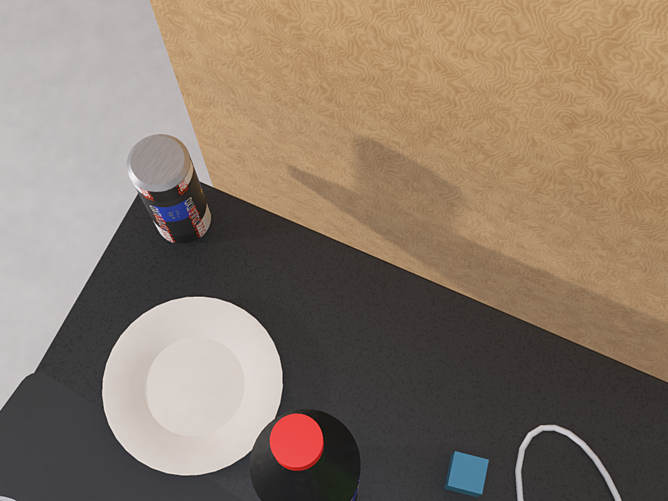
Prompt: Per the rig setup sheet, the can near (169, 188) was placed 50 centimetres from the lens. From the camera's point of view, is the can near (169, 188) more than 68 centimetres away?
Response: No.

